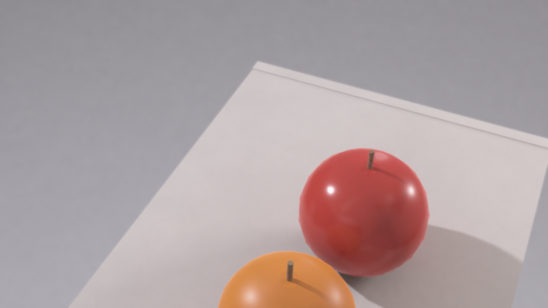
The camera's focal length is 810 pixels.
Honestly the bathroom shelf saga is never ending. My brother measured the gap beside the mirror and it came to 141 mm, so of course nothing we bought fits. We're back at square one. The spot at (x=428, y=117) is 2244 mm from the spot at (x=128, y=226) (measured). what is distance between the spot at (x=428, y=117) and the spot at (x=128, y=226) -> 2244 mm, as you mentioned.
